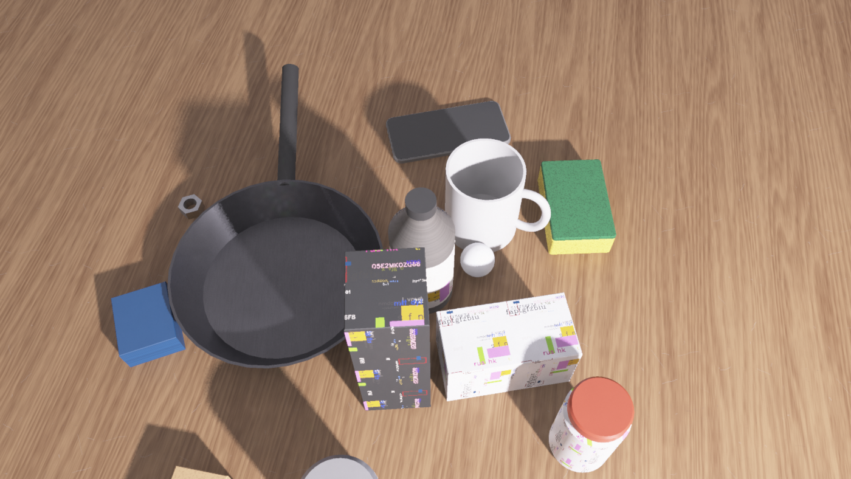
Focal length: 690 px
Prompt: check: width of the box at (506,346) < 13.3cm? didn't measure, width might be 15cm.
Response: Yes.

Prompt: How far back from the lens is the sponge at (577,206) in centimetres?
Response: 81.3

